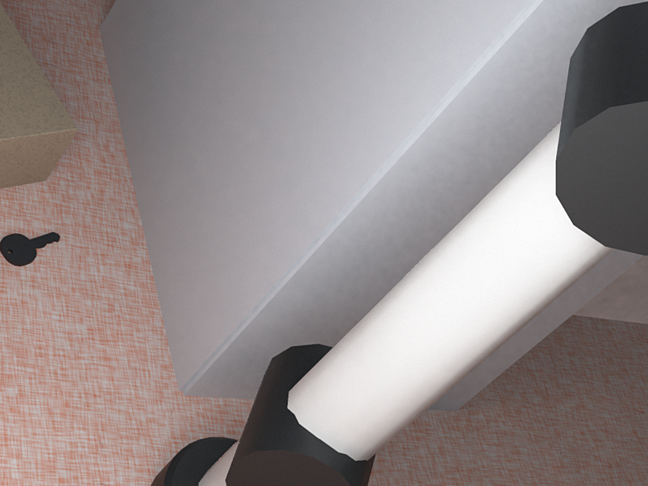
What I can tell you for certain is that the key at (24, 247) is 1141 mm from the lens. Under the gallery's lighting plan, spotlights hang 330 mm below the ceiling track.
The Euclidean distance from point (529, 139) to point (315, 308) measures 249 mm.
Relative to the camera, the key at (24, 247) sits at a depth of 1141 mm.
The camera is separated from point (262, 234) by 1059 mm.
